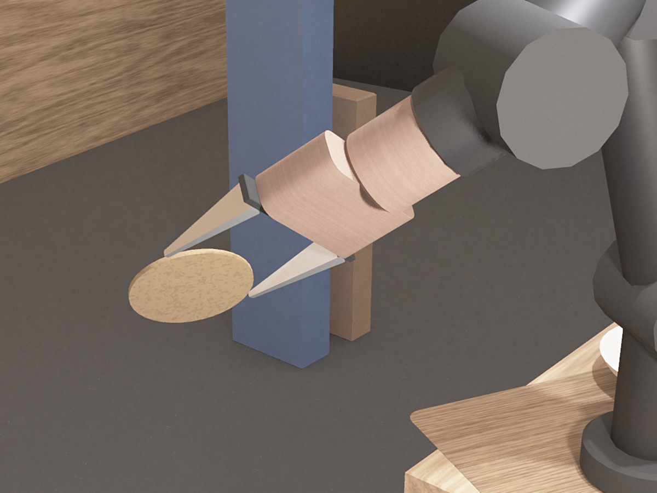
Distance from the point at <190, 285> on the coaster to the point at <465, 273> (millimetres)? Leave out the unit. 2444
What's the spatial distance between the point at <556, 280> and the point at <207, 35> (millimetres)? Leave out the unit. 1953
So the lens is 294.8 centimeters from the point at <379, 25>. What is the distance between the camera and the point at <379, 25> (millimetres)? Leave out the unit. 2948
